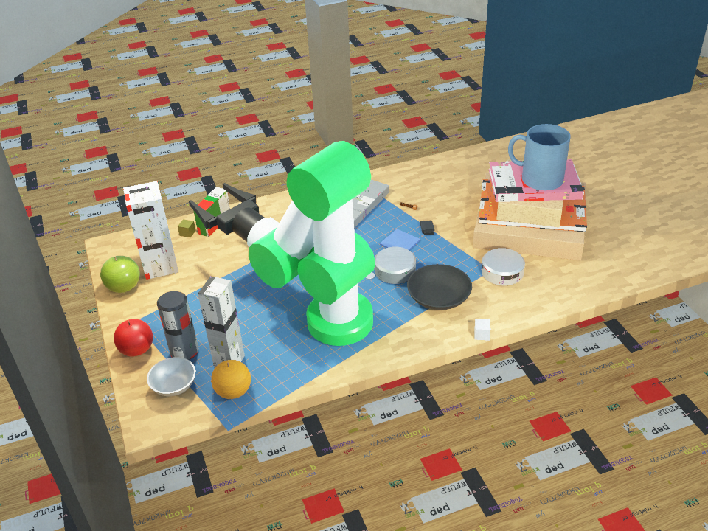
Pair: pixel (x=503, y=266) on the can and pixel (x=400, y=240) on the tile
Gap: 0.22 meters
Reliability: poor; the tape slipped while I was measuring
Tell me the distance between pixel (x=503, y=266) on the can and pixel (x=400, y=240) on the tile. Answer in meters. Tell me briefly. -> 0.24 meters or so.
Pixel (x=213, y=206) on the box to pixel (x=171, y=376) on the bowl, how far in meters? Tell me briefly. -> It's about 0.45 meters.
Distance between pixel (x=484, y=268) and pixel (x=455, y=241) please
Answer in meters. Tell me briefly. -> Somewhere around 0.14 meters.
